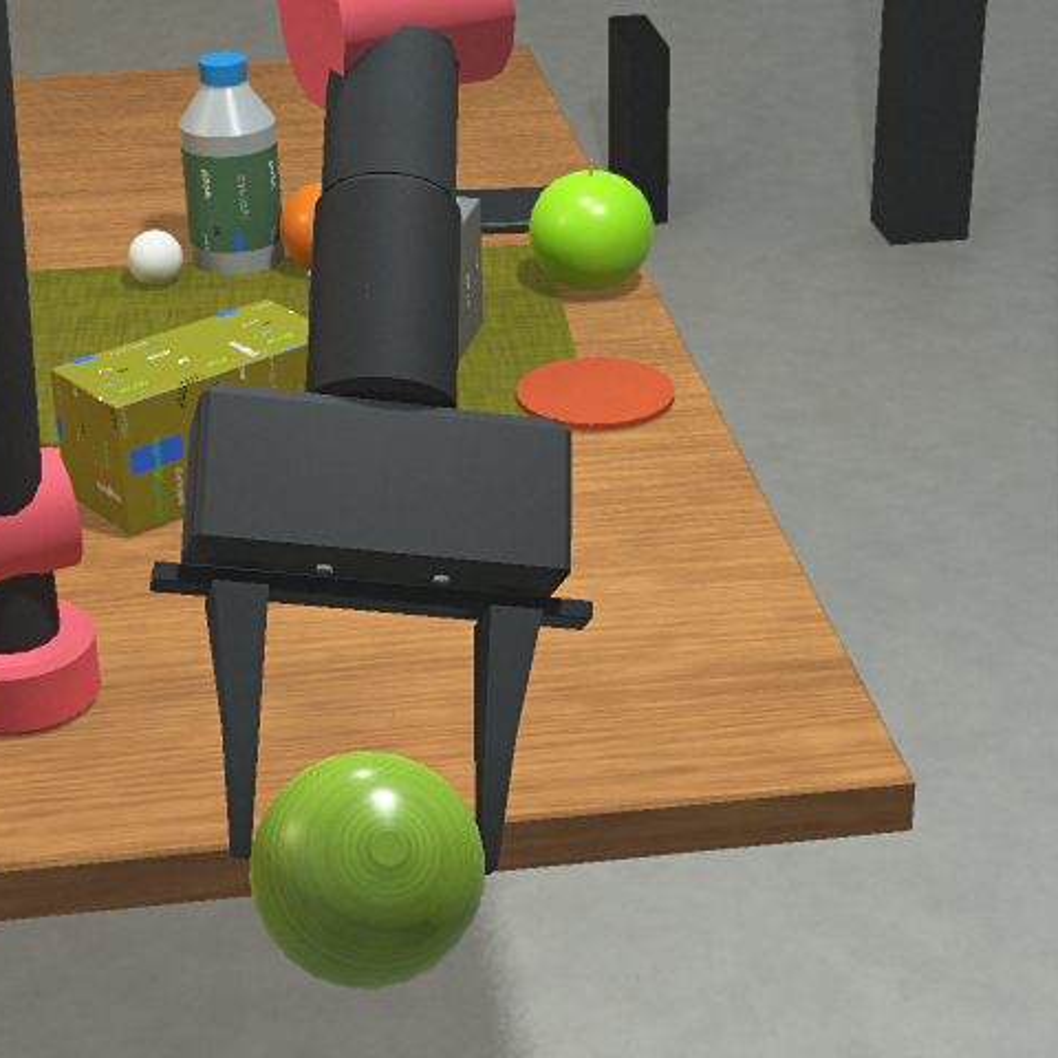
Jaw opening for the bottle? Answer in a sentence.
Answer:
The physical width of the bottle comes out to 5.9 cm.
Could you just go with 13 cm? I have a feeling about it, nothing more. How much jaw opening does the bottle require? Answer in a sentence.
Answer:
Measured across, the bottle comes to 5.9 cm.
